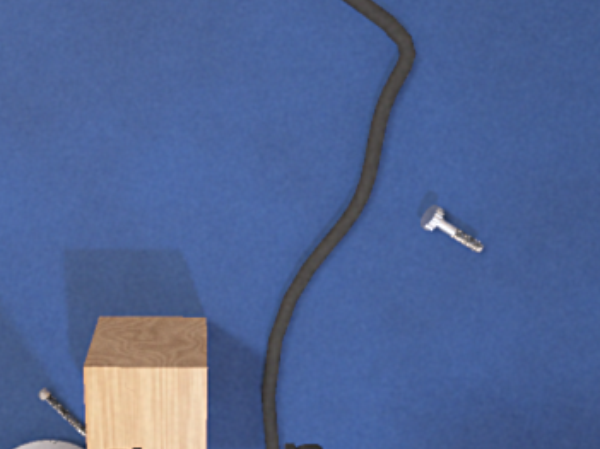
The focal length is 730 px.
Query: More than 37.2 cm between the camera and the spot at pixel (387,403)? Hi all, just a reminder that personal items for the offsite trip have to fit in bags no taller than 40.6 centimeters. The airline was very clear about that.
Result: No
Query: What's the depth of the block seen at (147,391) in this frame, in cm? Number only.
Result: 24.7
